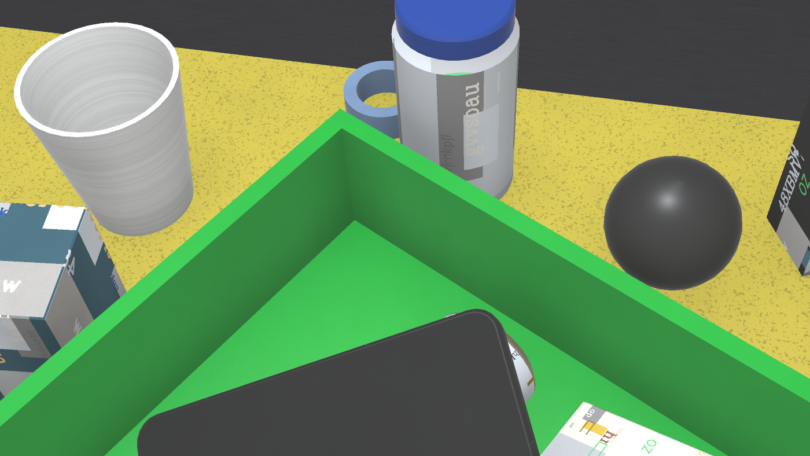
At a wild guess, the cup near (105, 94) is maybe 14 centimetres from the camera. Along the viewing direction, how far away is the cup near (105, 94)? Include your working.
Actual size ≈ 7.5 cm
Opposite edges: (60, 168), (180, 82)
Size in pixels = sqrt((180 - 60)^2 + (168 - 82)^2) = 148 px
Focal length ≈ 1040 px
Depth = focal length * actual size / size in pixels = 1040 * 7.5 / 148 = 52.7 cm
